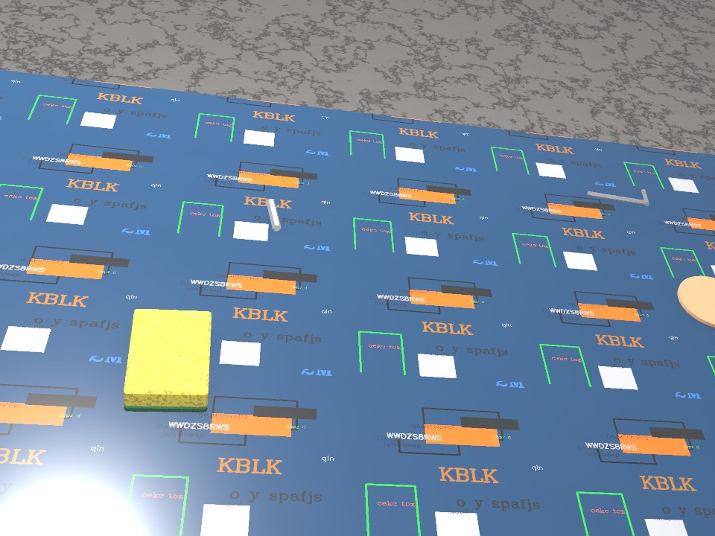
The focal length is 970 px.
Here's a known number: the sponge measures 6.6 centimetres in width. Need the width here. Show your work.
Actual span ≈ 6.6 cm (your figure)
No estimate is needed, so the answer is 6.6 cm.
